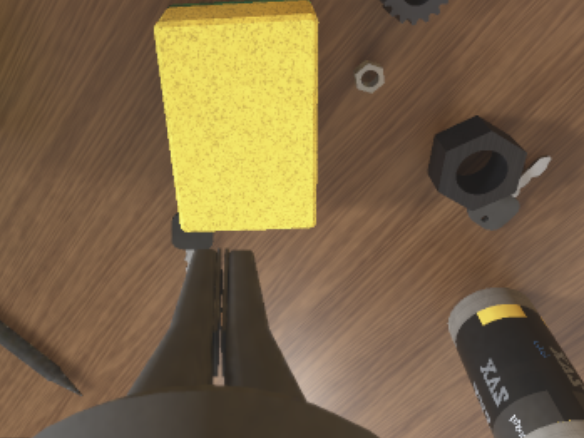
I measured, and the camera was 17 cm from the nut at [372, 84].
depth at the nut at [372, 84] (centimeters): 17
